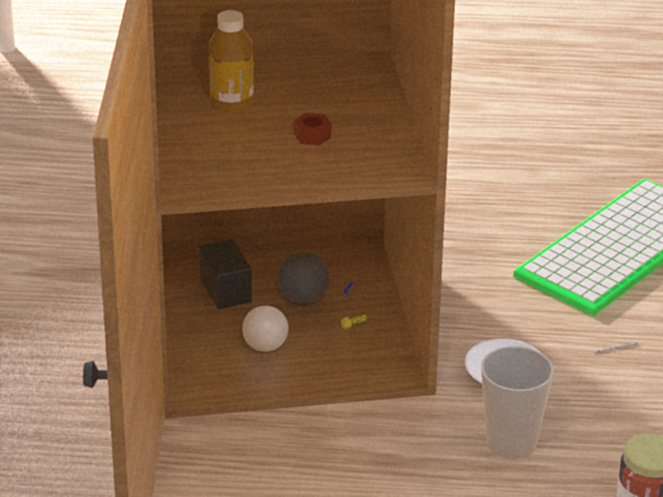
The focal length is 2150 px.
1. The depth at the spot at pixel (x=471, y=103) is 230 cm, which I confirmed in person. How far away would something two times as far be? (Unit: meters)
4.6
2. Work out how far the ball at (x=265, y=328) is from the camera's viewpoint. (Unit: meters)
1.9
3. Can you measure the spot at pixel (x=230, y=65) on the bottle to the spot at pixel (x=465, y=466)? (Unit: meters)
0.39
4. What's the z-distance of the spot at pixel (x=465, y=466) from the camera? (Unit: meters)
1.81
